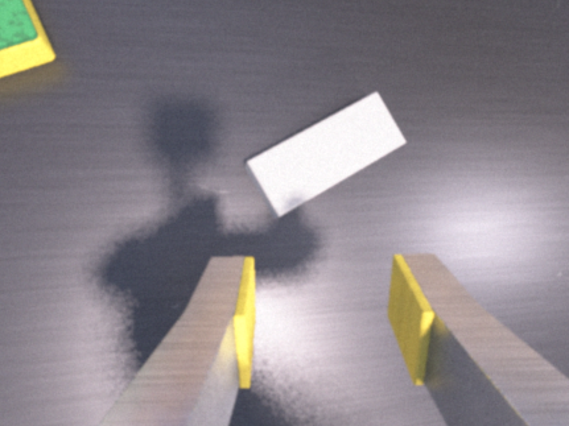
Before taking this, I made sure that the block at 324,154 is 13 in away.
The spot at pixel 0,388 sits 12 in from the camera.
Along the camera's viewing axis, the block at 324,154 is 13 in out.
